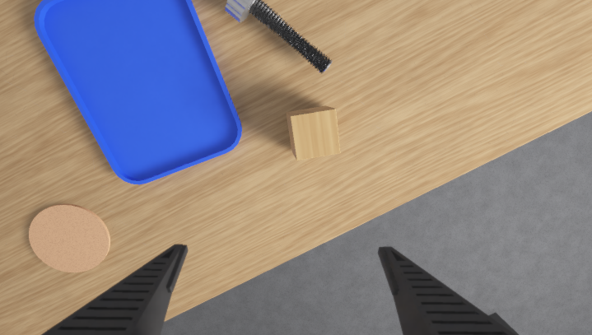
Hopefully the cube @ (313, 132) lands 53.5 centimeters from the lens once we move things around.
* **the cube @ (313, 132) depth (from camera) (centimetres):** 32.3
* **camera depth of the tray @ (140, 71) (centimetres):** 32.7
